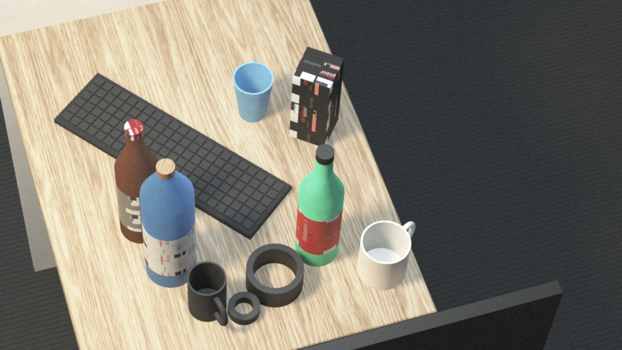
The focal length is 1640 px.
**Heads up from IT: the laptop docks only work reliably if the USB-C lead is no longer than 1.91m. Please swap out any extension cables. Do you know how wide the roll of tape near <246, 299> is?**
0.05m, roughly.

